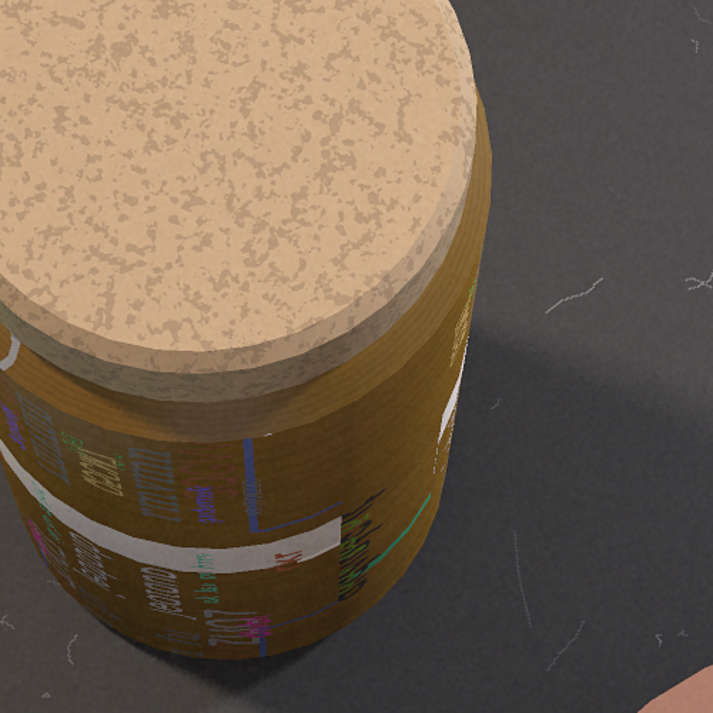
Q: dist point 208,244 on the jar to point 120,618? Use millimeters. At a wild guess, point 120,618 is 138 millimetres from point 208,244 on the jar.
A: 131 millimetres.
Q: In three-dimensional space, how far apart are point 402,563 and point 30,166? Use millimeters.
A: 142 millimetres.
